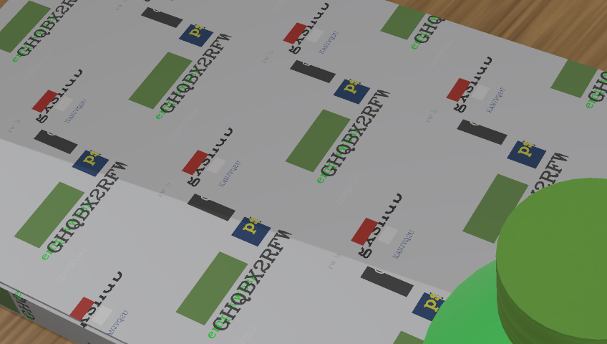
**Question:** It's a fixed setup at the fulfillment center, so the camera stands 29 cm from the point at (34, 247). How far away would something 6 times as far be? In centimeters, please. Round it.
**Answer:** Going by the figure you gave, it's 174 cm.

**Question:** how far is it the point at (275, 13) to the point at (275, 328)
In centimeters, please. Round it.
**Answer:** 9 cm

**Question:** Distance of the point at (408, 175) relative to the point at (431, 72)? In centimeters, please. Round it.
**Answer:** It comes to 3 cm.

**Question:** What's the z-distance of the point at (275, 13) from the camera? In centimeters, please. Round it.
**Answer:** Depth: 33 cm.

